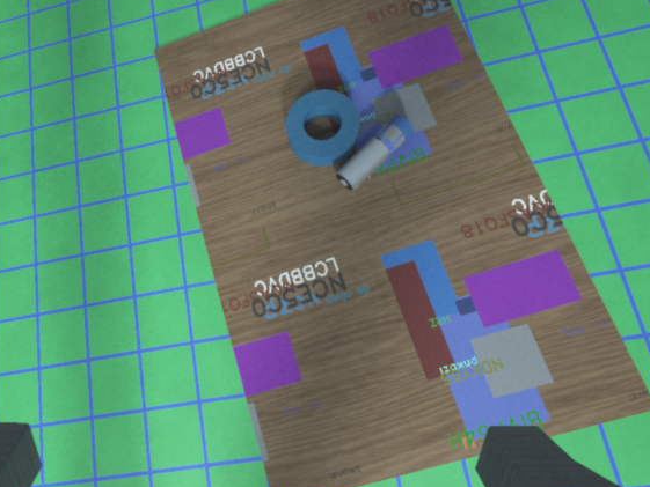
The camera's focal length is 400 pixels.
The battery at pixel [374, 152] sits 33.4cm from the camera.
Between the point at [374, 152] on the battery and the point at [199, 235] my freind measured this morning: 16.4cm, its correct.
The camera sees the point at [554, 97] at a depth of 36.7cm.
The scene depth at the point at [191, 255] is 34.1cm.
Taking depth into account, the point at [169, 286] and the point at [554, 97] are 35.9cm apart.
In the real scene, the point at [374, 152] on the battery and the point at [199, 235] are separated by 16.4cm, point to point.
